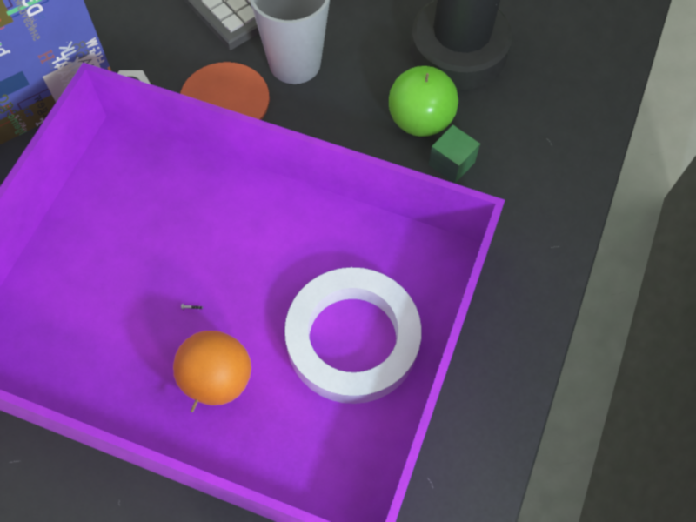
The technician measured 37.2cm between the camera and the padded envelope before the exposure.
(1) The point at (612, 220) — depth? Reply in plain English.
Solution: The point at (612, 220) sits 157.8cm from the camera.
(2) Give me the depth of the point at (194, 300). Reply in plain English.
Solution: The distance between the lens and the point at (194, 300) is 70.6cm.
